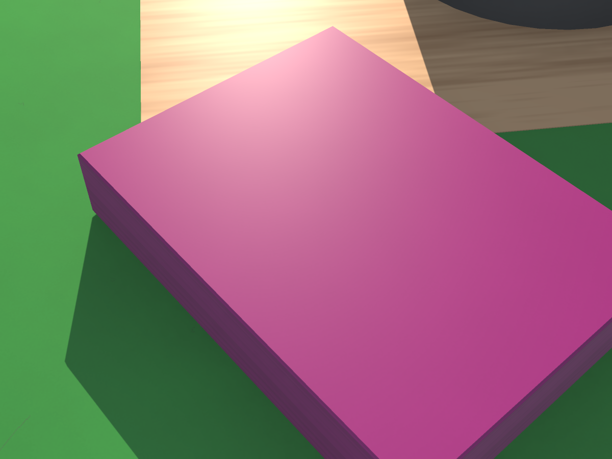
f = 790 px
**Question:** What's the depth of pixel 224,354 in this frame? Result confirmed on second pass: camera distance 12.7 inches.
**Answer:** 12.7 inches

